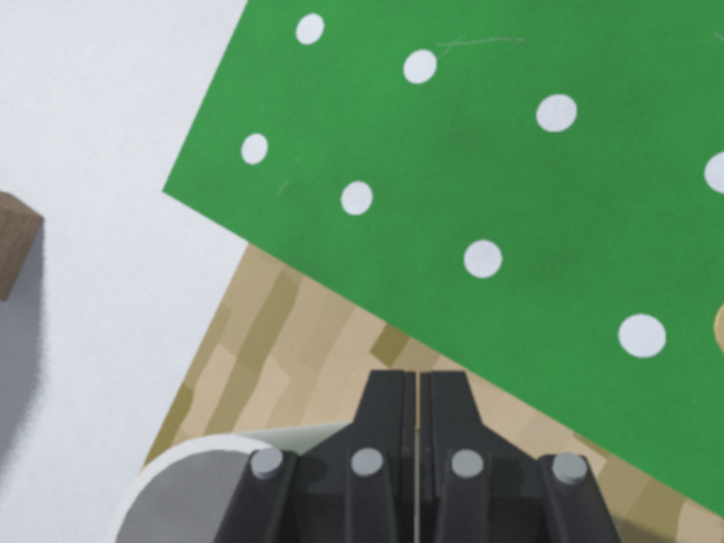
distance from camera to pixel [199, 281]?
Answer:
1038 millimetres
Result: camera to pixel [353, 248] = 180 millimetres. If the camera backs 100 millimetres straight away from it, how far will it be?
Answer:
280 millimetres
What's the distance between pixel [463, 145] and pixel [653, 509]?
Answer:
126 millimetres
